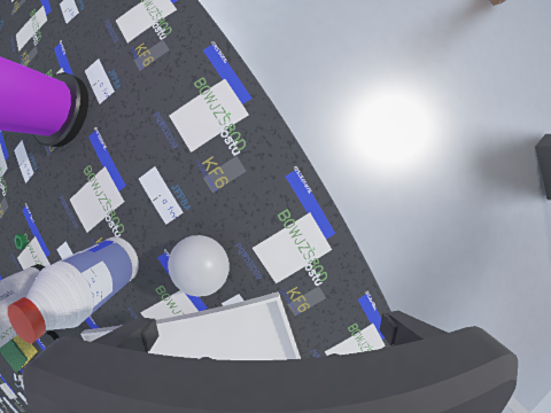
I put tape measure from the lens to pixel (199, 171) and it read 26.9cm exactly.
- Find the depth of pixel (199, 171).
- 26.9cm
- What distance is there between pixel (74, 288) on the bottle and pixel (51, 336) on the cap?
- About 26.4cm
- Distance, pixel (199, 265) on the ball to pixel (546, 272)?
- About 258.2cm
